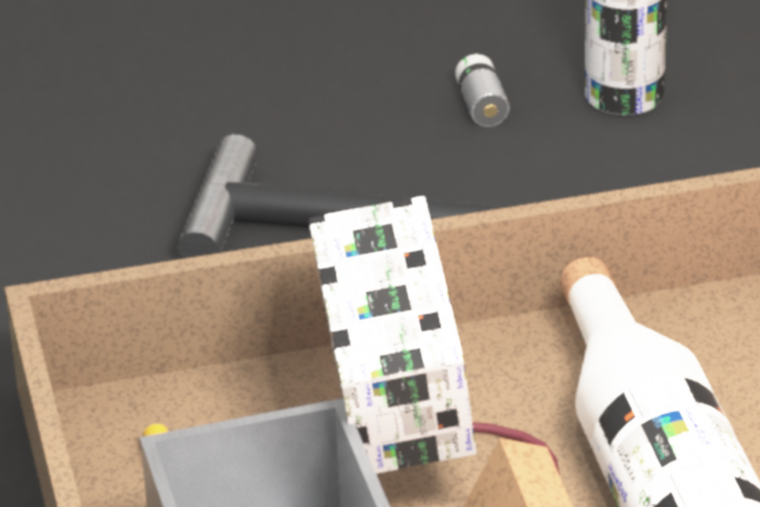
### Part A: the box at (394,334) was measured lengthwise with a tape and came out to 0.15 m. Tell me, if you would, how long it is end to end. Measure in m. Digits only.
0.15

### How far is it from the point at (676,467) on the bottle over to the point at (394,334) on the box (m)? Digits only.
0.17

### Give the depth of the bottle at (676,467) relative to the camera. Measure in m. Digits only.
1.75

